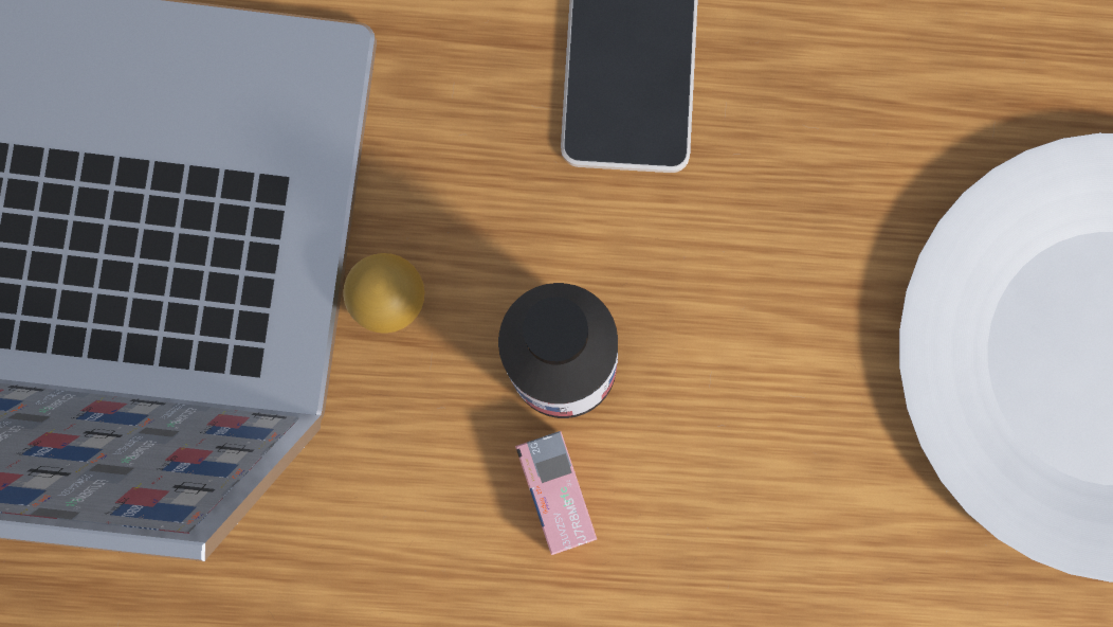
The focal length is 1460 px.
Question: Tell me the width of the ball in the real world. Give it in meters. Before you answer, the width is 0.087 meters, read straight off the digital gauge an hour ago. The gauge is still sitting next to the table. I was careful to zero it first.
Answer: 0.087

